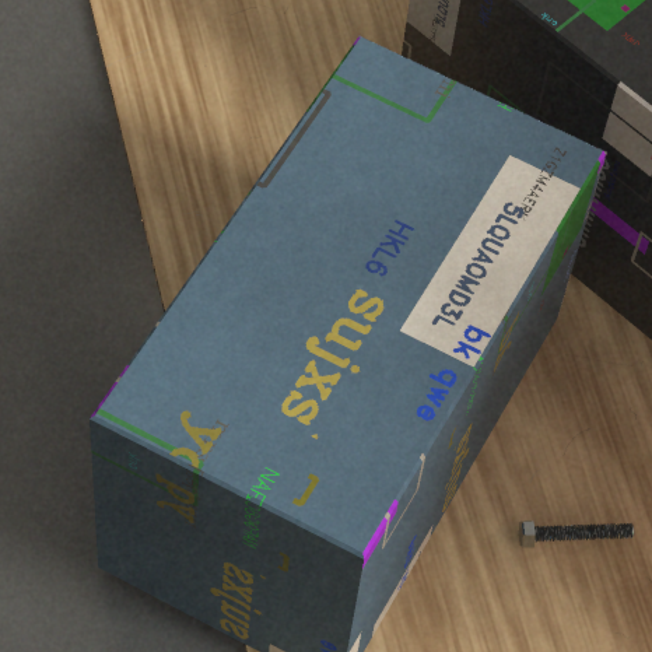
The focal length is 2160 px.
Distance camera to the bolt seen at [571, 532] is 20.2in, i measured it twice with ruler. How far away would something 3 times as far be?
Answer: 60.6in
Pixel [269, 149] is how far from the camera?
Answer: 22.6in
